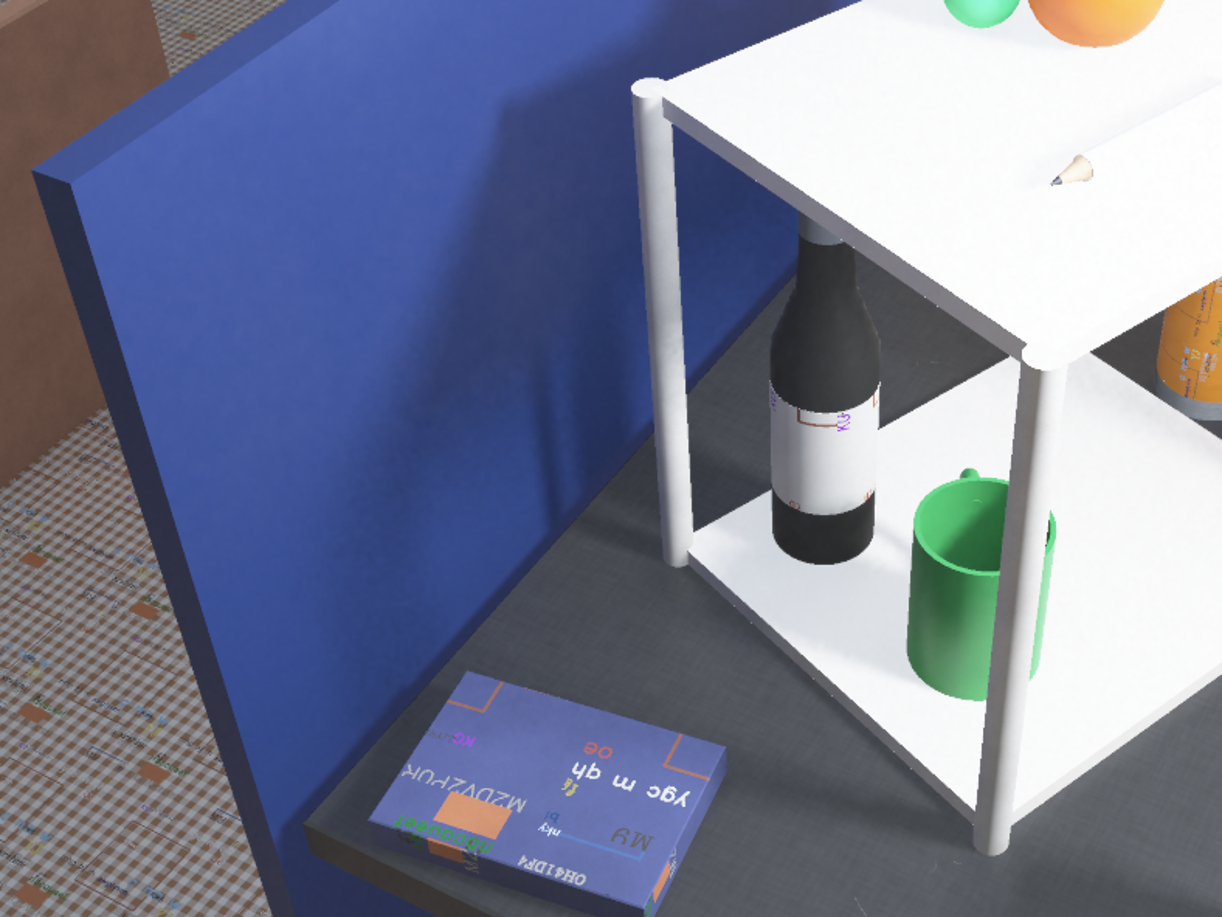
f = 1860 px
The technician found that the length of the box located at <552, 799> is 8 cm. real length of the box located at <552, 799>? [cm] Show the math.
Physical span = 8.0 cm (your figure)
There's nothing to calculate: the length is 8.0 cm.
